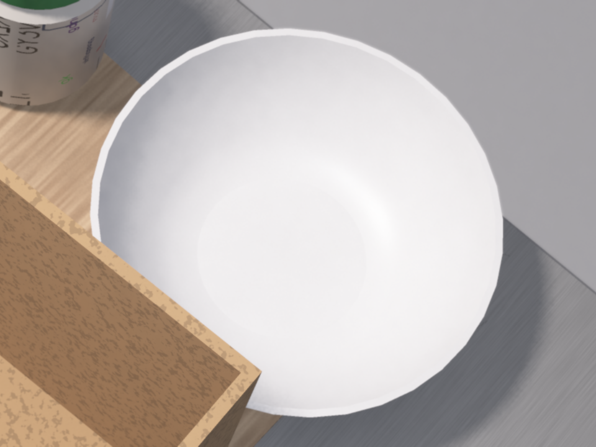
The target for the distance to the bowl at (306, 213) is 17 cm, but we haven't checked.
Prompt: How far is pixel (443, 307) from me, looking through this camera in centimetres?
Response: 103.8

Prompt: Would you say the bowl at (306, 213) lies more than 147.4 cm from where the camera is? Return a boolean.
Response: False

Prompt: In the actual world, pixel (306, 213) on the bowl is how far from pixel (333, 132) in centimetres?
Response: 3.6

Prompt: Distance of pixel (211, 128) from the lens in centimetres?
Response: 106.3

